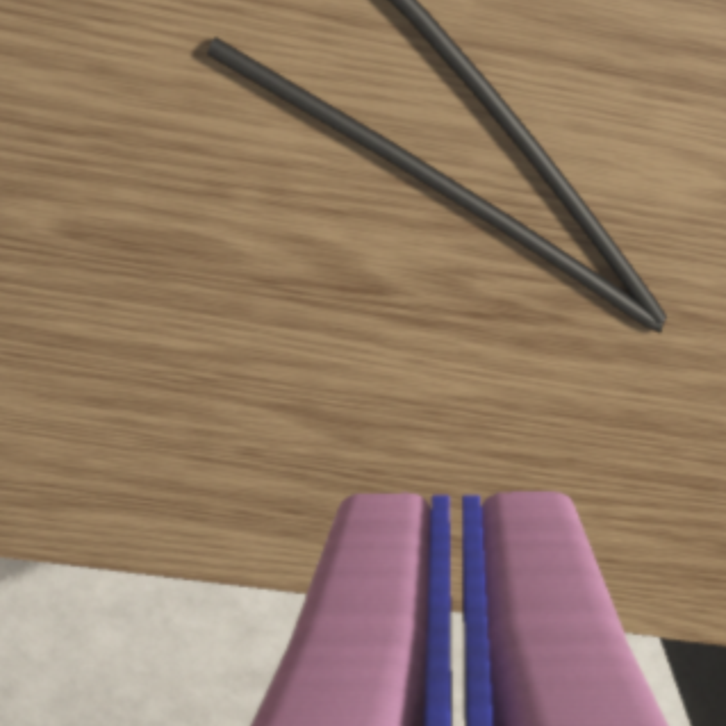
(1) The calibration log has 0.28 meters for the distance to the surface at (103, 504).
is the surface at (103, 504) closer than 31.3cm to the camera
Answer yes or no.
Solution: yes
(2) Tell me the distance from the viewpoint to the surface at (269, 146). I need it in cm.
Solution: 23.3
